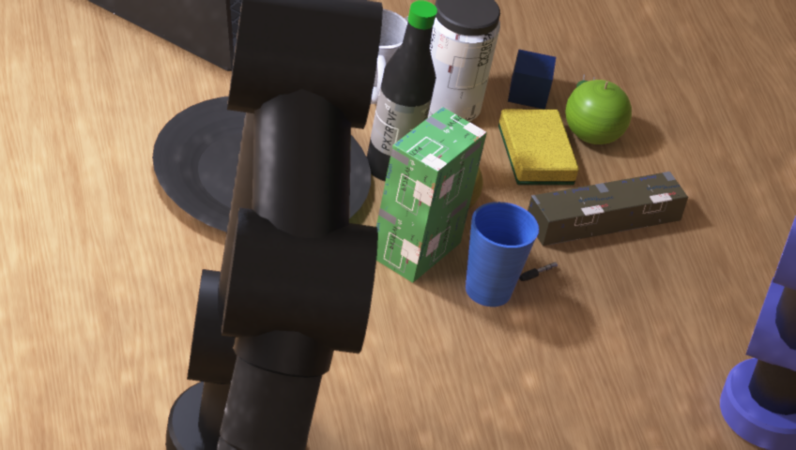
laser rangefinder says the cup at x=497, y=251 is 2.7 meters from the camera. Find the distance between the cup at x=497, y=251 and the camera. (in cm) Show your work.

Depth = 270.0 cm (from the question)
Answer: 270.0 cm
